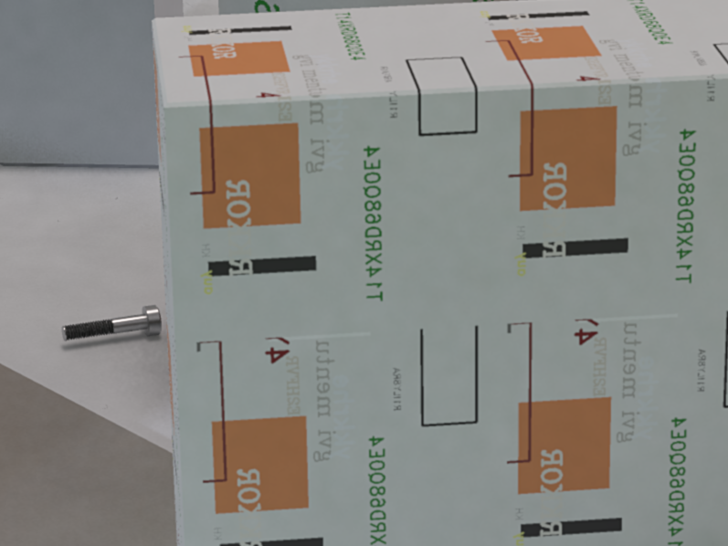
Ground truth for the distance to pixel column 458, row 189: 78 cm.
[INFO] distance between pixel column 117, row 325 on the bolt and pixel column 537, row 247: 36.7 cm
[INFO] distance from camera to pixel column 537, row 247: 78.9 cm
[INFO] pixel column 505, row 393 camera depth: 80.6 cm
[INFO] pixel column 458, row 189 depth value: 78 cm
